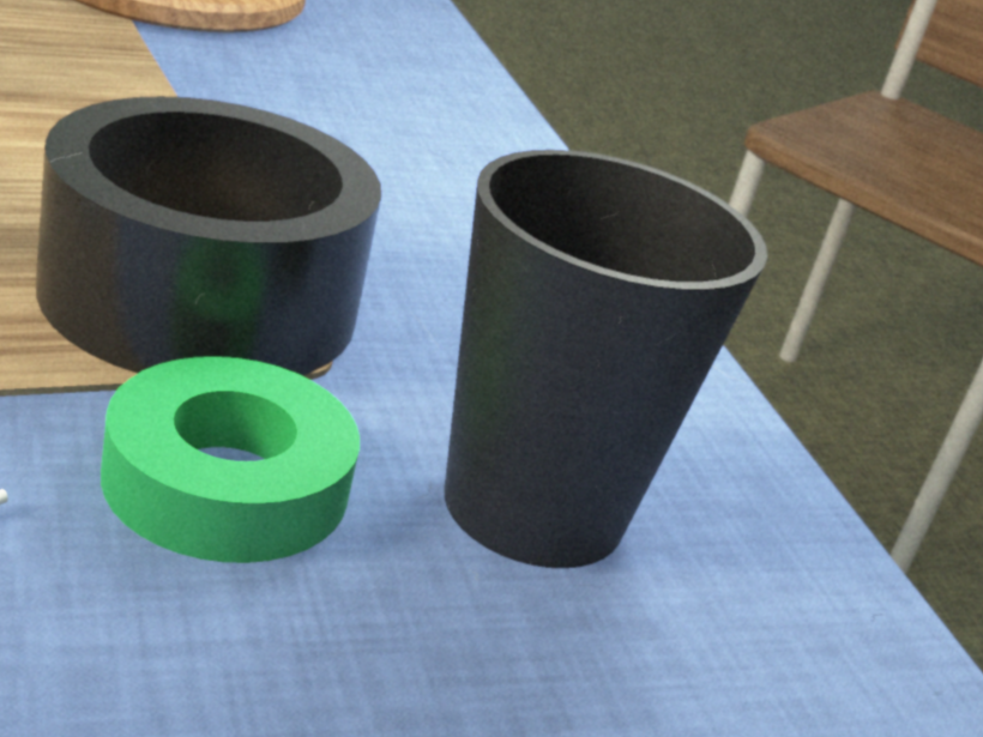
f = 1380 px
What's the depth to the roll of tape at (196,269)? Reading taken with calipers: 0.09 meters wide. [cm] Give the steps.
True size = 9.0 cm, as given
Endpoints: (40, 227), (370, 249)
Size in the image = √((370 − 40)² + (249 − 227)²) = 331 px
Depth = focal length × true size ÷ size in the image = 1380 × 9.0 ÷ 331 = 37.5 cm
